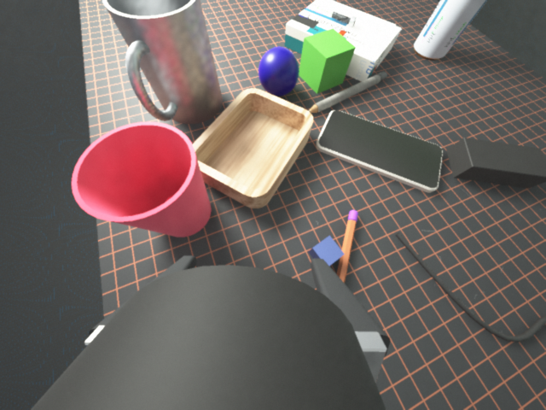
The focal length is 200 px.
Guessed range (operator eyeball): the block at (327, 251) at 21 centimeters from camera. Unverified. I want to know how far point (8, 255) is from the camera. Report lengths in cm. 84.3
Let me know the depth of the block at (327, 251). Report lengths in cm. 17.7
